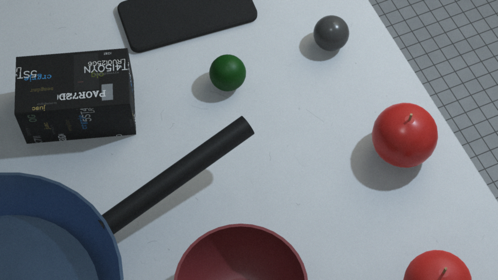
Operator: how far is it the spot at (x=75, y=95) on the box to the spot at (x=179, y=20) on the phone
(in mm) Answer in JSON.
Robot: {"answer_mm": 176}
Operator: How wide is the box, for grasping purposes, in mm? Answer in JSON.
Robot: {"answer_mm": 120}
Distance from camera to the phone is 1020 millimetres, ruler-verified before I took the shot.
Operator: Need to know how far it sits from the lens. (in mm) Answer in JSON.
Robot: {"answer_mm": 1020}
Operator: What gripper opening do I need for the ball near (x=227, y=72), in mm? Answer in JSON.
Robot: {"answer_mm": 39}
